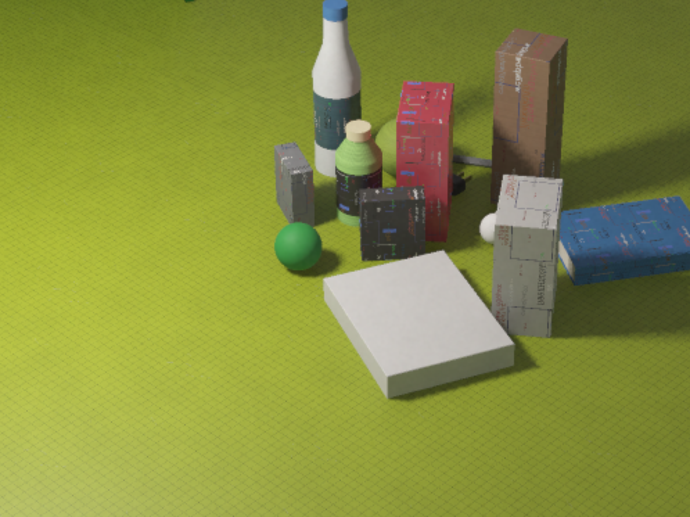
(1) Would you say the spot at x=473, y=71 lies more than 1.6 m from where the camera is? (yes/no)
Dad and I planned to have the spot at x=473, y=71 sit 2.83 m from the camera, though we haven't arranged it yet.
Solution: yes
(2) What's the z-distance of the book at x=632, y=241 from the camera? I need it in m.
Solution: 2.14 m
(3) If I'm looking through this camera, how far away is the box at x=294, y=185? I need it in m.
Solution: 2.17 m
